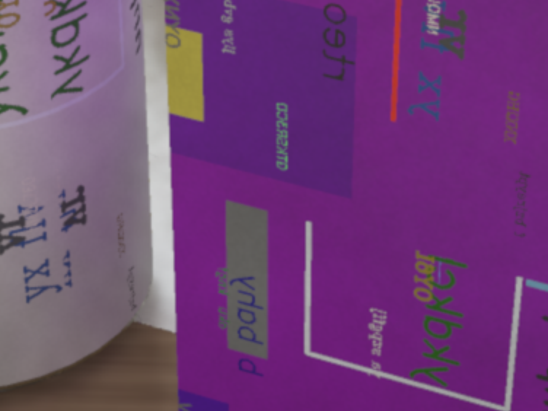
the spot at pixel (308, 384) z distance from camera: 32 cm
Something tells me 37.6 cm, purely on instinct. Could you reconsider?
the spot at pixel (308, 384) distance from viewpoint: 32 cm
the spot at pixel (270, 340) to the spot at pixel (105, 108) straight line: 6.5 cm
